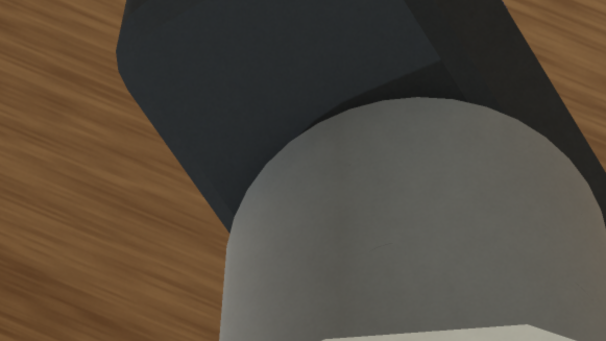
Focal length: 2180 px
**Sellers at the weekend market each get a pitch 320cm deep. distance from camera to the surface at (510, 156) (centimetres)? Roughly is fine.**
Roughly 25cm

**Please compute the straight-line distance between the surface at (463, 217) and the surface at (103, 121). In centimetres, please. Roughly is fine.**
Roughly 114cm

